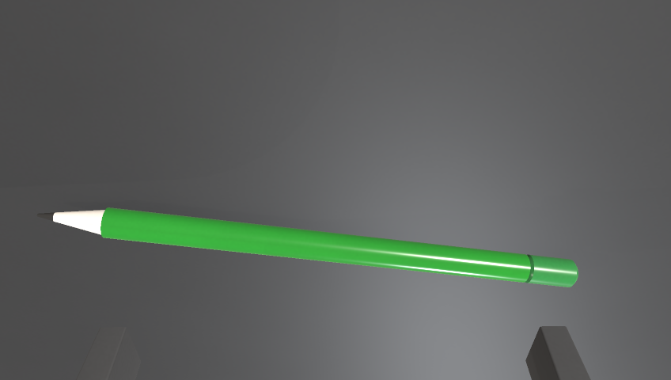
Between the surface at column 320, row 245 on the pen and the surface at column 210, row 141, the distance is 3.7 cm.
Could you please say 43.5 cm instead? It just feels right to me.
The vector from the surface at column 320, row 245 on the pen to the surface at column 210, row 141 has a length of 3.7 cm.
